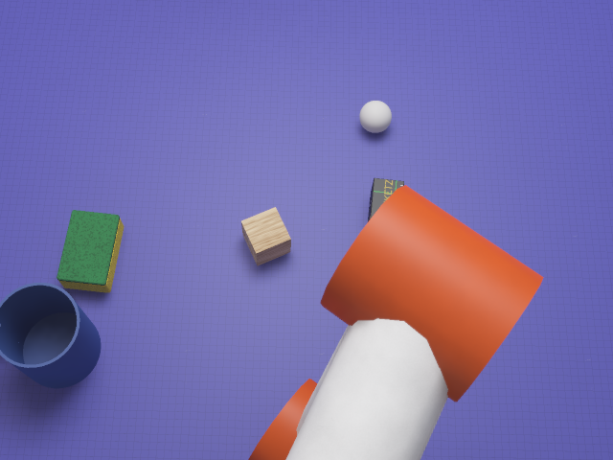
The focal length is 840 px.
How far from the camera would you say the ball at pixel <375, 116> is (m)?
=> 1.025
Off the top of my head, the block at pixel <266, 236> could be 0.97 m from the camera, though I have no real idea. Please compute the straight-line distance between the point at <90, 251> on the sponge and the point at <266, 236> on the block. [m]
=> 0.2
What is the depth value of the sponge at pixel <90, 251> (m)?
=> 0.956
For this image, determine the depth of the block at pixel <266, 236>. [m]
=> 0.958
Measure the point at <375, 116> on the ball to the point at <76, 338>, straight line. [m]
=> 0.438
